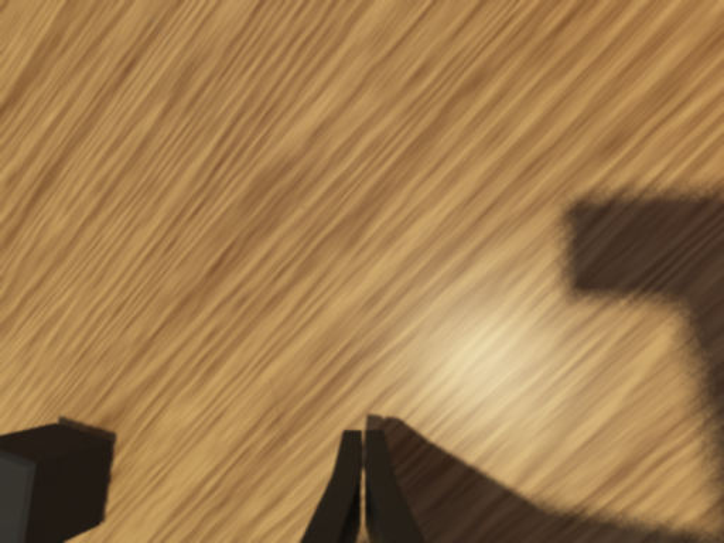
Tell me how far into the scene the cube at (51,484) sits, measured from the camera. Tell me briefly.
Estimated at 16.2 centimetres.
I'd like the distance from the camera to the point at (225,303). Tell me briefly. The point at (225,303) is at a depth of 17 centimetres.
17 centimetres.
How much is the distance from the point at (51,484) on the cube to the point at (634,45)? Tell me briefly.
It comes to 22.7 centimetres.
